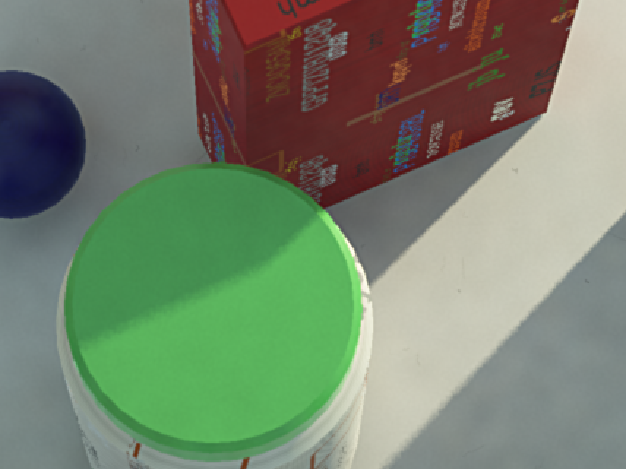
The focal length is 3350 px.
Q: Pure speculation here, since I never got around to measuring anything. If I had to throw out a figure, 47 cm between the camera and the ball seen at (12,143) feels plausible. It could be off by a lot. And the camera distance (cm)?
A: 87.4 cm
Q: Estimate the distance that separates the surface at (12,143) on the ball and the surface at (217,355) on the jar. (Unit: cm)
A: 14.1 cm
